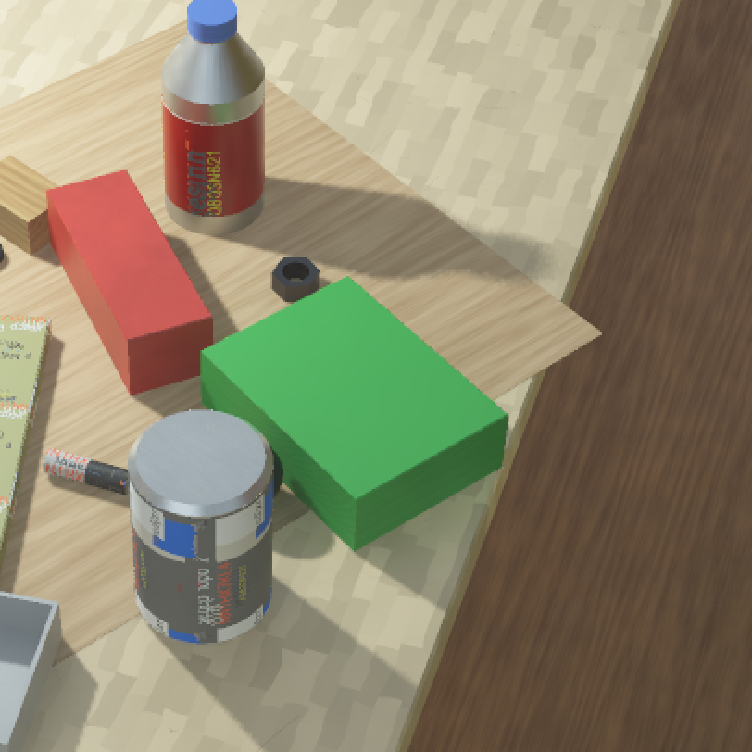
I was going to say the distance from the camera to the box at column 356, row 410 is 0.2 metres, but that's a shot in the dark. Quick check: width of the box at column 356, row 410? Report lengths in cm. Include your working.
Depth ≈ 128.8 cm
Opposite edges: (264, 319), (445, 497)
Apparent size = sqrt((445 - 264)^2 + (497 - 319)^2) = 254 px
Focal length ≈ 2270 px
True size = depth * apparent size / focal length = 128.8 * 254 / 2270 = 14.4 cm
